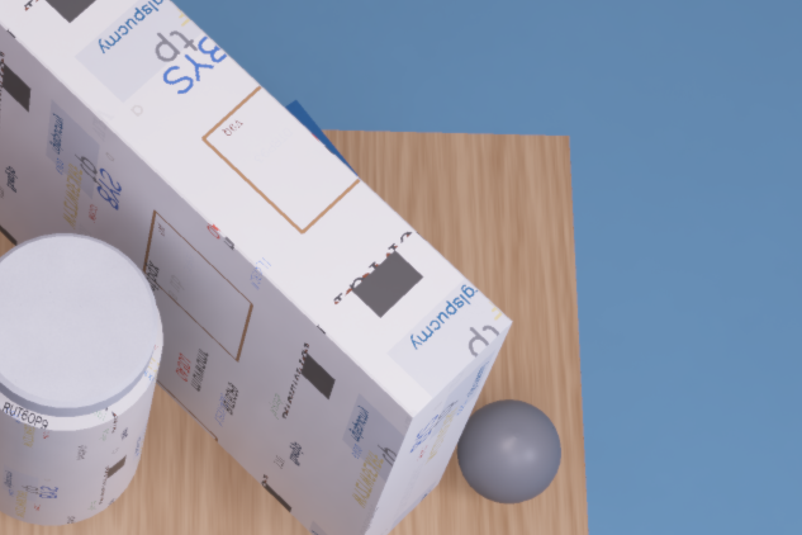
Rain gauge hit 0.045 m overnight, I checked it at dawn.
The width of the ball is 0.04 m.
